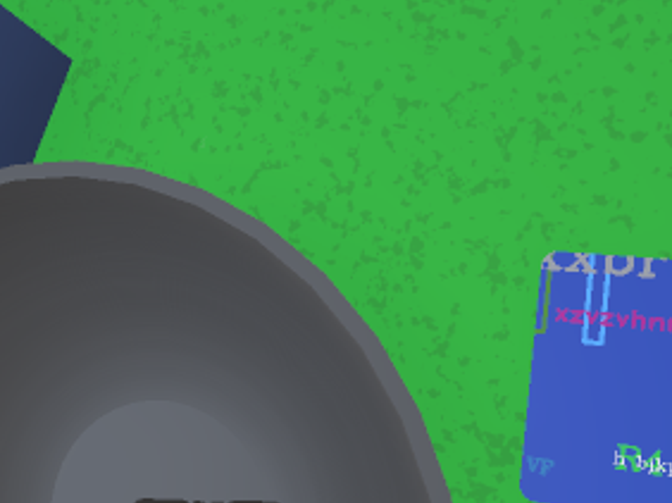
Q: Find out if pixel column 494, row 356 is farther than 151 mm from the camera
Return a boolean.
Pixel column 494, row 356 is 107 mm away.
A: false
